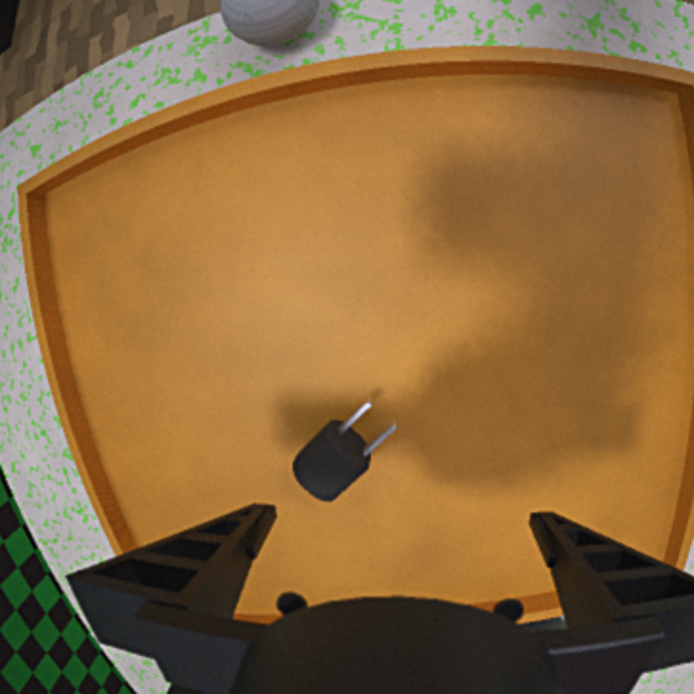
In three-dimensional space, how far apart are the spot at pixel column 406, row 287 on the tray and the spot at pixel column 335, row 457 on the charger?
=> The spot at pixel column 406, row 287 on the tray and the spot at pixel column 335, row 457 on the charger are 68mm apart.
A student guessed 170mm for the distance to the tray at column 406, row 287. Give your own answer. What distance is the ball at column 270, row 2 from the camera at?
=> The ball at column 270, row 2 sits 115mm from the camera.
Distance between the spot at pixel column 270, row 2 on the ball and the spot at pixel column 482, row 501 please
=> The spot at pixel column 270, row 2 on the ball and the spot at pixel column 482, row 501 are 216mm apart.
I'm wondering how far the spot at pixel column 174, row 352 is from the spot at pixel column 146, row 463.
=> Between the spot at pixel column 146, row 463 and the spot at pixel column 174, row 352, the distance is 61mm.
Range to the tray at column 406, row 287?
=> Along the camera's viewing axis, the tray at column 406, row 287 is 158mm out.
